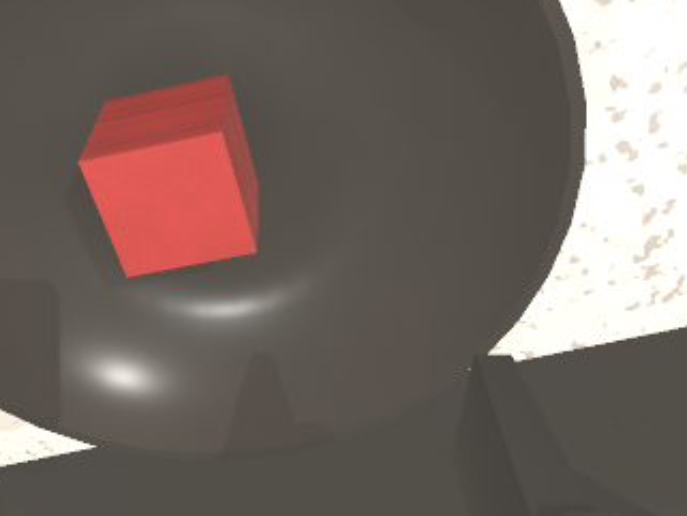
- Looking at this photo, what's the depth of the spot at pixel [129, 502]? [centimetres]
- Around 130.3 cm
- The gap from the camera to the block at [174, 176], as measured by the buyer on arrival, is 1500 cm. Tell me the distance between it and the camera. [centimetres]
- 1500 cm can't be right. It looks like about 14.7 cm.
